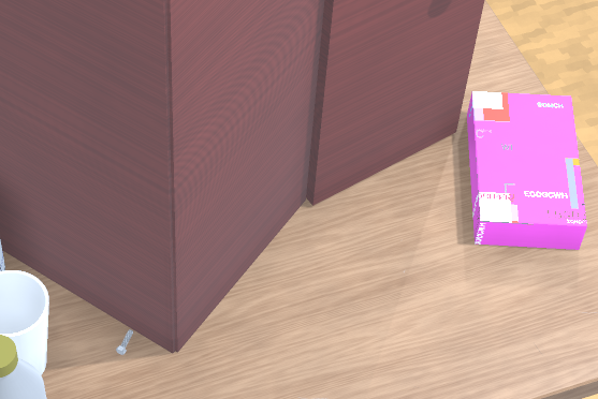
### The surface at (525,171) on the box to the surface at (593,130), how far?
101.7 cm

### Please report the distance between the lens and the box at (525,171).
139.1 cm

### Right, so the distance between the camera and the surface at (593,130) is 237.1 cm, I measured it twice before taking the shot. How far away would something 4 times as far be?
948.4 cm

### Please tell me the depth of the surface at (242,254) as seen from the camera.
131.5 cm

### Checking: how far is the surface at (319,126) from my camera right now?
130.6 cm

